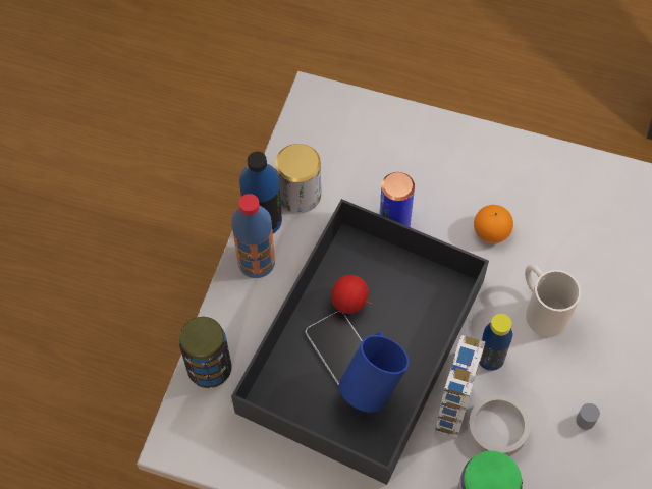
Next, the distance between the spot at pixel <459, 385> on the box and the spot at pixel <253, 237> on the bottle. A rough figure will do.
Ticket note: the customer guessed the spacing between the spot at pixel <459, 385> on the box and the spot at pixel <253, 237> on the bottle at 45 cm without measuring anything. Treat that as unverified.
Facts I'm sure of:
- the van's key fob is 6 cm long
Approximately 40 cm
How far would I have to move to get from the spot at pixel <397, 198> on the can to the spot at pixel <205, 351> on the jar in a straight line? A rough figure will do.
Approximately 39 cm
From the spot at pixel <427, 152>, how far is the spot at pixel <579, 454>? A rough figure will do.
Approximately 58 cm
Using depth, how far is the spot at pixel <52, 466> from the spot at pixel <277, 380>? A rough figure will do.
Approximately 81 cm
